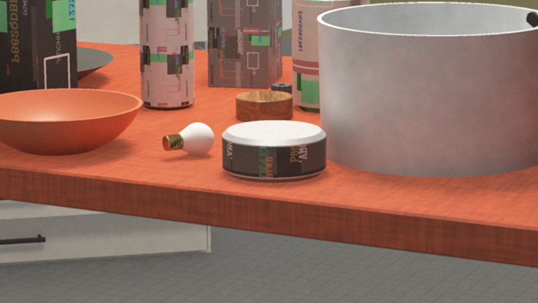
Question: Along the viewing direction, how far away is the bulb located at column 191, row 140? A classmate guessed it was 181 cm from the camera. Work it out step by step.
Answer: Actual size ≈ 2.3 cm
Opposite edges: (188, 125), (188, 152)
Size in pixels = 152 − 125 = 27 px
Focal length ≈ 1710 px
Distance = focal length × actual size ÷ size in pixels = 1710 × 2.3 ÷ 27 = 145.7 cm
